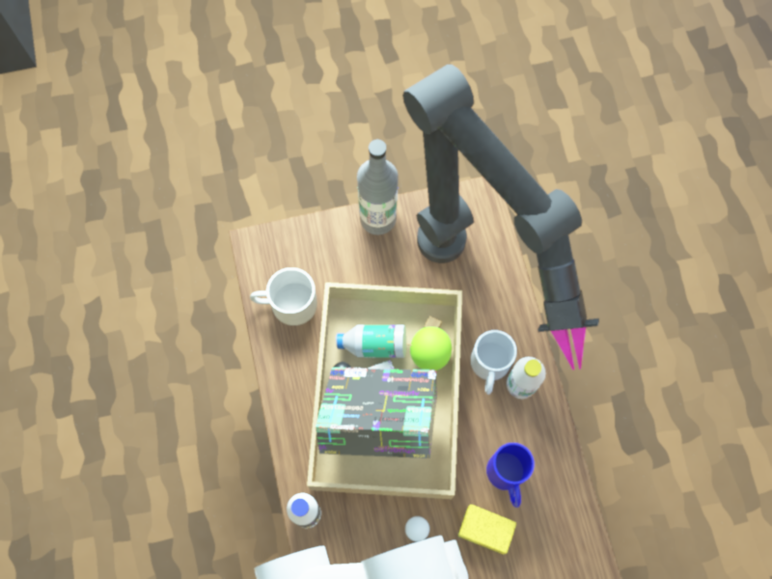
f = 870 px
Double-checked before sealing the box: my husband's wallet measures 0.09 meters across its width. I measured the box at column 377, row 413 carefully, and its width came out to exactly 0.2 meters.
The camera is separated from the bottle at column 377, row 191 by 1.62 meters.
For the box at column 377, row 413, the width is 0.2 meters.
